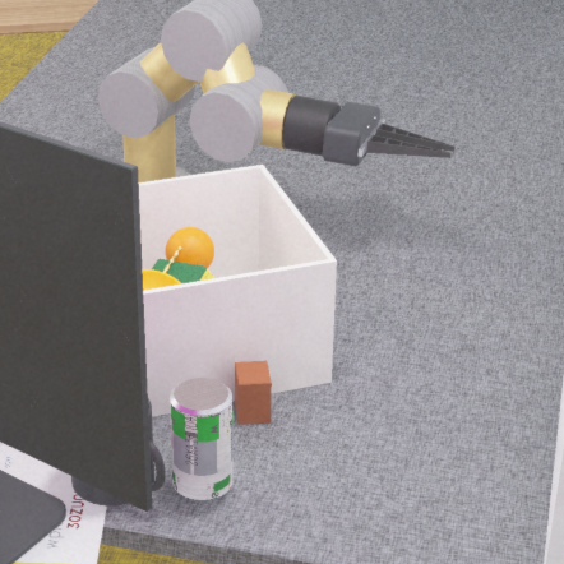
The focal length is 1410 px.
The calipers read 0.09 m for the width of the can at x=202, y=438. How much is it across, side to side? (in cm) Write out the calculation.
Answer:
Real span ≈ 9.0 cm (your figure)
Answer: 9.0 cm
